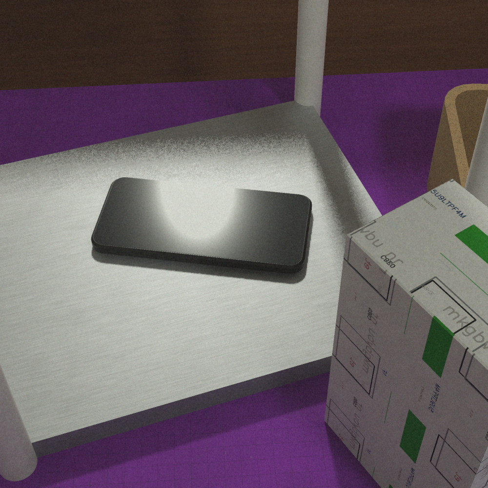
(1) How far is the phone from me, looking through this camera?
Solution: about 55.6 cm
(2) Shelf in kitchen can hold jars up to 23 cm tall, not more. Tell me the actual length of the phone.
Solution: about 14 cm
